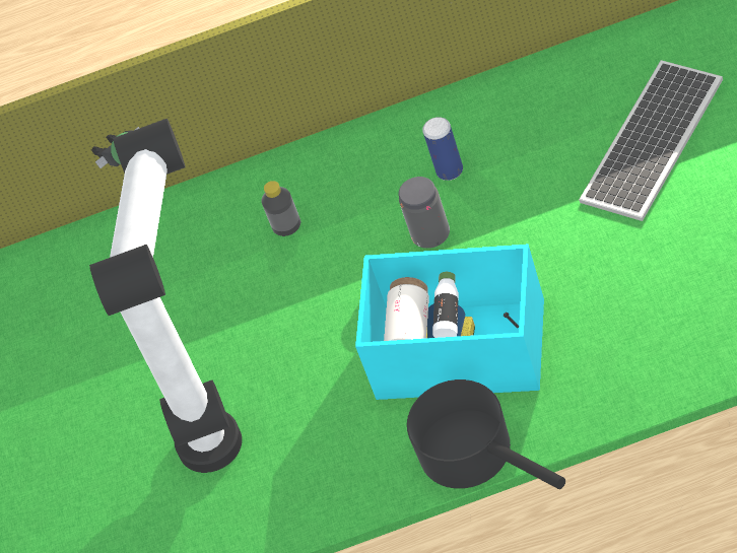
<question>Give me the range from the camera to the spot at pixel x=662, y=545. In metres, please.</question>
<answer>5.4 meters.</answer>
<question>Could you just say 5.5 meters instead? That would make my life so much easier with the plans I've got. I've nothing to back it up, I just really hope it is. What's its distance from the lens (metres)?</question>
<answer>5.4 meters.</answer>
